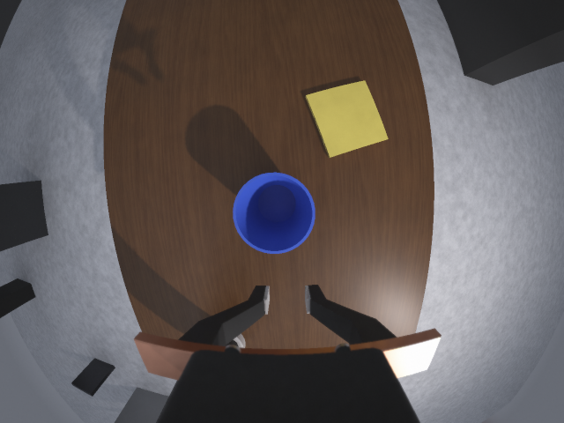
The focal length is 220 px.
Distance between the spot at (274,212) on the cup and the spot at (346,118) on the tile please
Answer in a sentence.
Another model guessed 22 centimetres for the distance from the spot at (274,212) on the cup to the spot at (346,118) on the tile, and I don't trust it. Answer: In the real scene, the spot at (274,212) on the cup and the spot at (346,118) on the tile are separated by 16.5 centimetres, point to point.
